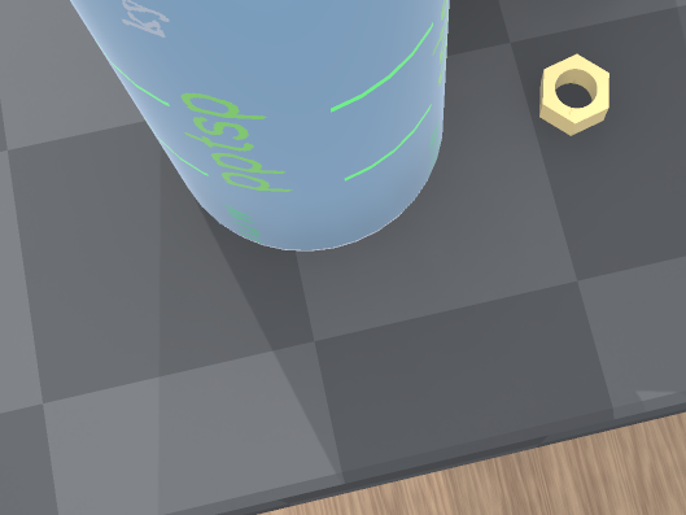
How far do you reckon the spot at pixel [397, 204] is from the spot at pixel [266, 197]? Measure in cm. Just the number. 3.2
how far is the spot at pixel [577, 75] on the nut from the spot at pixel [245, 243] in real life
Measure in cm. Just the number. 7.4
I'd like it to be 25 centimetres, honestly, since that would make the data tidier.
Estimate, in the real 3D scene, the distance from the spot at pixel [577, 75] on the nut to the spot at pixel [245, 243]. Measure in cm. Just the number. 7.4
